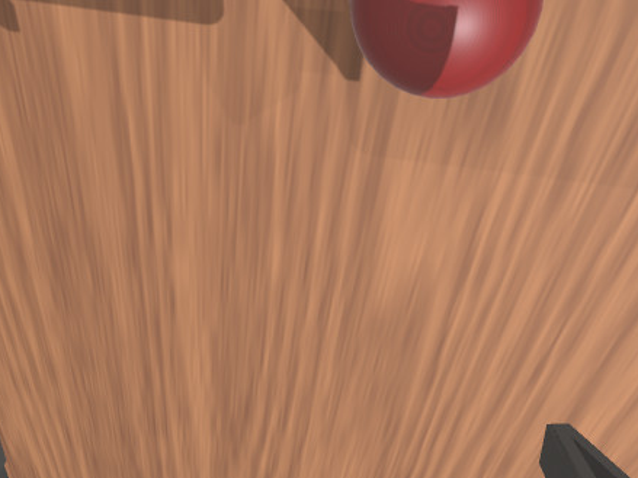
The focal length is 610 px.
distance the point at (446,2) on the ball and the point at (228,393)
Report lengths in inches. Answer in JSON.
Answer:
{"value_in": 8.2}
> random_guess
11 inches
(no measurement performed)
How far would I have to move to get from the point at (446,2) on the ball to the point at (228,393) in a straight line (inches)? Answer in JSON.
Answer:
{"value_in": 8.2}
